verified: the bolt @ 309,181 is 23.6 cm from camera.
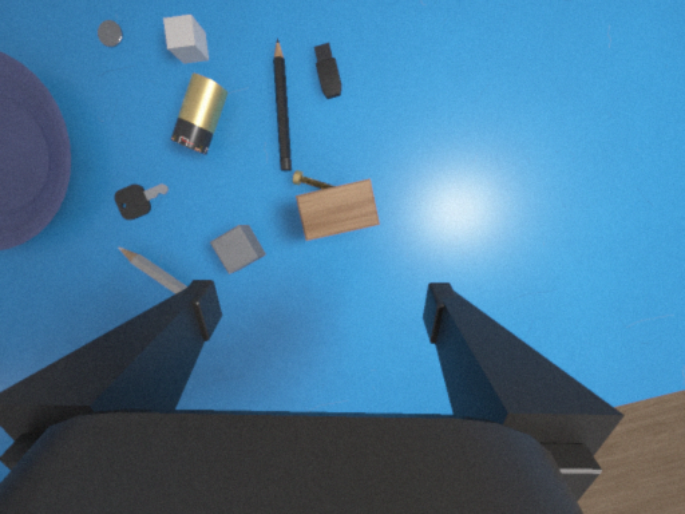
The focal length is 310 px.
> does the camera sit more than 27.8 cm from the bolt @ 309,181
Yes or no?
no
